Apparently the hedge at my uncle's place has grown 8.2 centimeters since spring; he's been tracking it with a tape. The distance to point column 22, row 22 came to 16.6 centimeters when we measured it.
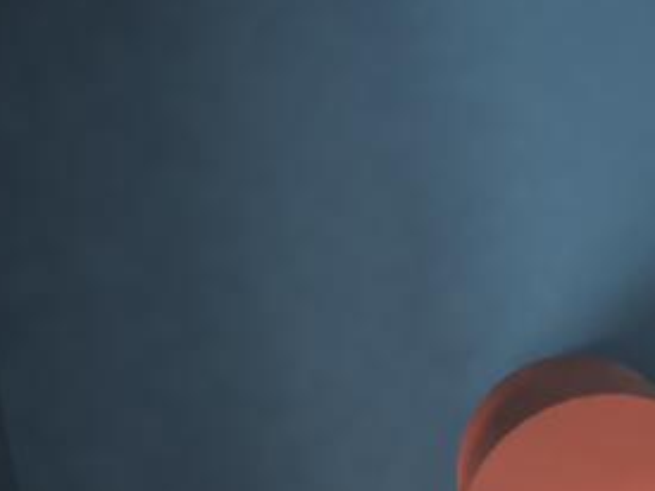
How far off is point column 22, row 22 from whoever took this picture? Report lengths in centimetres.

16.6 centimeters

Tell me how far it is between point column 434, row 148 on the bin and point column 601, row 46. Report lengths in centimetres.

3.7 centimeters

